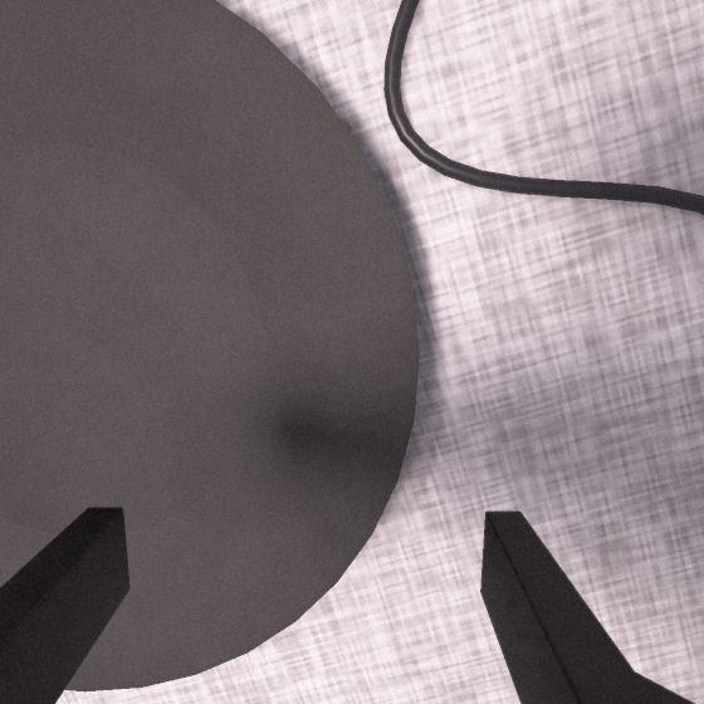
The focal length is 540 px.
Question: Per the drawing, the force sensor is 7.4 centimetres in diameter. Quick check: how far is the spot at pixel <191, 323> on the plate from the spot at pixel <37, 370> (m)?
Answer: 0.061

